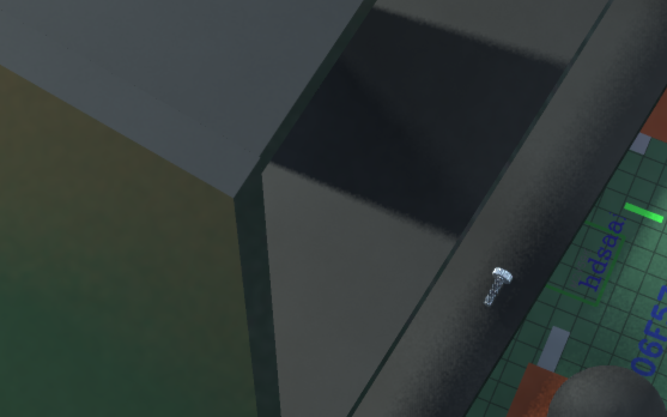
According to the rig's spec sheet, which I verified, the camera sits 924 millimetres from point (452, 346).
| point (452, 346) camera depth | 924 millimetres. |
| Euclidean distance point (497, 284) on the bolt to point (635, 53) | 111 millimetres. |
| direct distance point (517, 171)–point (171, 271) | 479 millimetres. |
